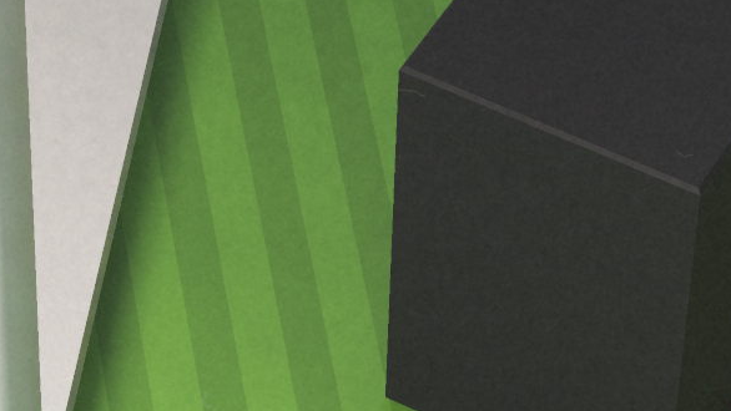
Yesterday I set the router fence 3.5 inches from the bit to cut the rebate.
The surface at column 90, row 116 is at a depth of 37 inches.
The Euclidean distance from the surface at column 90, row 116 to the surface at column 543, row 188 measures 5 inches.
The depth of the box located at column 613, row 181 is 32 inches.
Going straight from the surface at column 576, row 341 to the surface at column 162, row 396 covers 3 inches.
